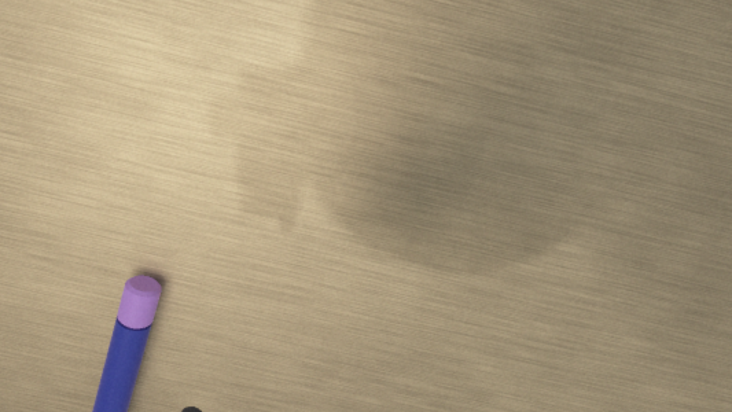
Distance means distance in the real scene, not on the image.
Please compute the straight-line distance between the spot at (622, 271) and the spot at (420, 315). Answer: approx 58 mm
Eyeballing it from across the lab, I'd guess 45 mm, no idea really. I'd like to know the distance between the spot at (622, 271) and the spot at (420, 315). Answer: Straight line: 58 mm.
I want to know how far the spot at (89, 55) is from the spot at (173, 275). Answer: 64 mm
